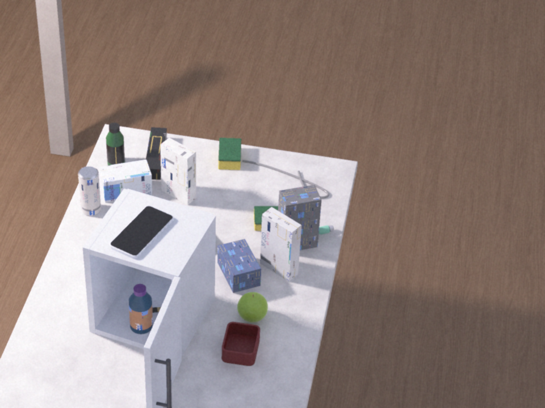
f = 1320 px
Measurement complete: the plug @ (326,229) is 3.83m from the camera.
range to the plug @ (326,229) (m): 3.83
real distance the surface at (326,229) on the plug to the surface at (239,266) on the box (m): 0.33
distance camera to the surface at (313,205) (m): 3.68
